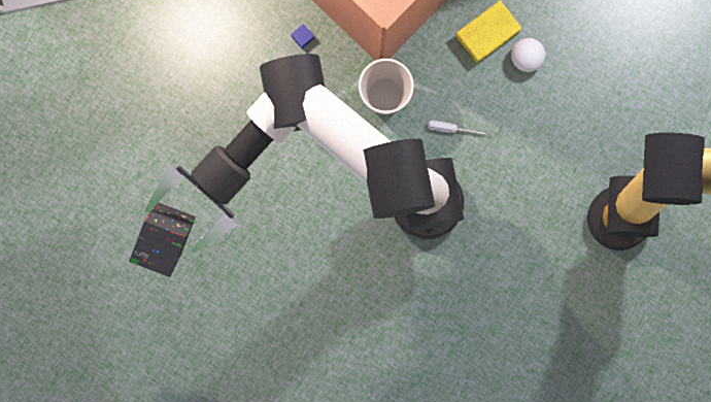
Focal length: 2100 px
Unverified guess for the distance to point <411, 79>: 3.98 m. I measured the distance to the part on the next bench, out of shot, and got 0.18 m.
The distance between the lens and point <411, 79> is 3.43 m.
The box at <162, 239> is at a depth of 3.11 m.
